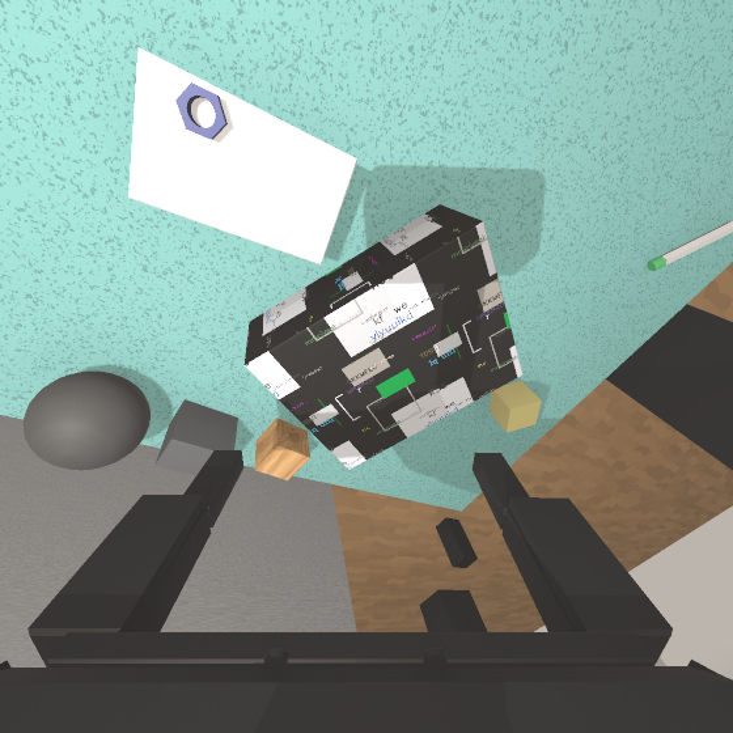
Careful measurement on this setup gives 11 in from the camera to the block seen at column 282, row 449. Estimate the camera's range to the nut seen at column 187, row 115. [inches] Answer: About 5.2 in.
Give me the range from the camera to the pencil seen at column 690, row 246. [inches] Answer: About 11.6 in.
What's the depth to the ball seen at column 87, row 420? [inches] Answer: About 7.8 in.
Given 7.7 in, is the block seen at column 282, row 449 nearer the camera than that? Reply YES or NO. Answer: NO.
